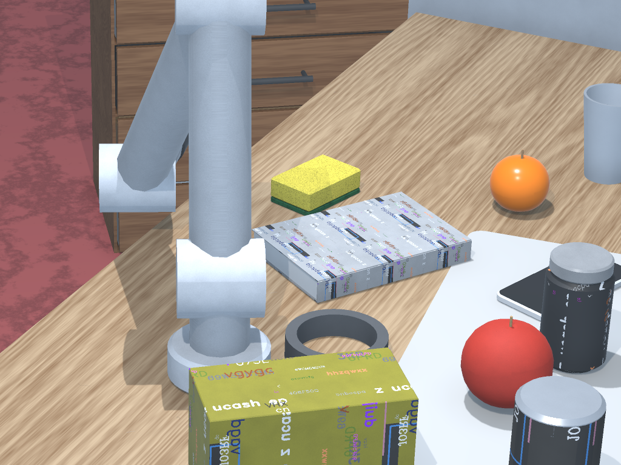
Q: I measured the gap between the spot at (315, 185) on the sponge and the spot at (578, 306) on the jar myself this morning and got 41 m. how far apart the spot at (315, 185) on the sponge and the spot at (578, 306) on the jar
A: That 41 m doesn't fit this picture. I'd estimate 41 cm.
